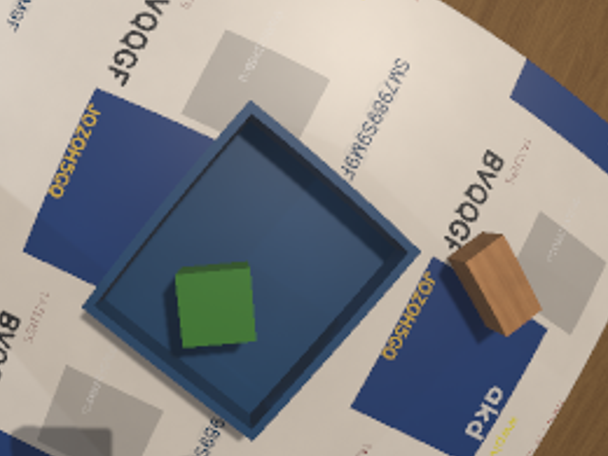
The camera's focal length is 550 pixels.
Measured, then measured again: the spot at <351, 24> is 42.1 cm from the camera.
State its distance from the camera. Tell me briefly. That's given as 42.1 cm.
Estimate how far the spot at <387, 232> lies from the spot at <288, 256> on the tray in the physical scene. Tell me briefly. I get 7.6 cm.
